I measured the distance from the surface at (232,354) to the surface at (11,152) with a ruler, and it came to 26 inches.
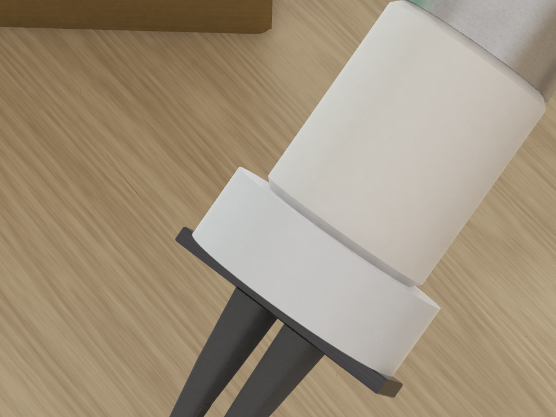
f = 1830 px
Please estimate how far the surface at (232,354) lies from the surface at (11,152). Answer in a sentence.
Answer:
I get 26 inches.
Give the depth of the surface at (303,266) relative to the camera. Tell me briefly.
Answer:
Depth: 30.6 inches.
